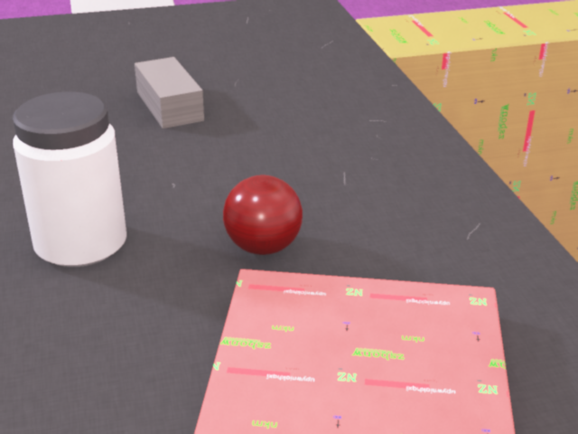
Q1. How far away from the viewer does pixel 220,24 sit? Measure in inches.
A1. 39.6

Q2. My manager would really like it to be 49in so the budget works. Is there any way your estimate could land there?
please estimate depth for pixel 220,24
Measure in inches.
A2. 39.6

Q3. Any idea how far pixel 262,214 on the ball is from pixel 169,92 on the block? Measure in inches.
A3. 9.6

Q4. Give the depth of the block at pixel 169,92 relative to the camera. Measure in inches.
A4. 30.4

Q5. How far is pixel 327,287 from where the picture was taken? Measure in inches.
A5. 21.4

